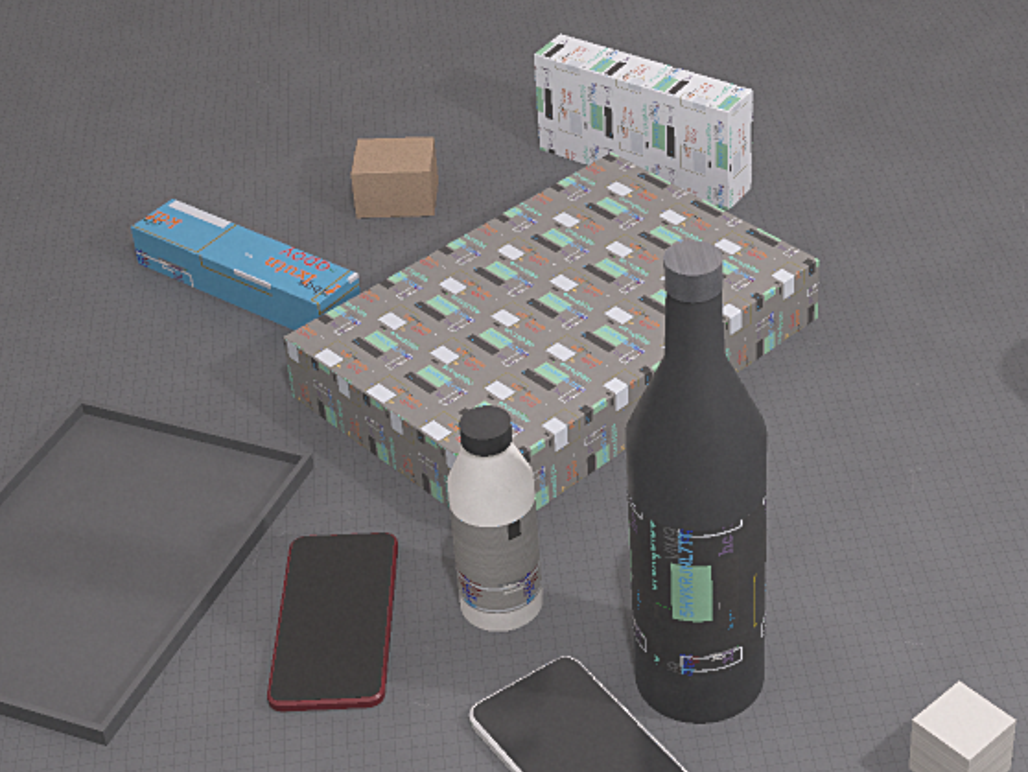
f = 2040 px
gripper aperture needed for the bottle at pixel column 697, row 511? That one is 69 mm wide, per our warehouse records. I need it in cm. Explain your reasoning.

Actual size = 6.9 cm (from the question)
There's nothing to calculate: the width is 6.9 cm.
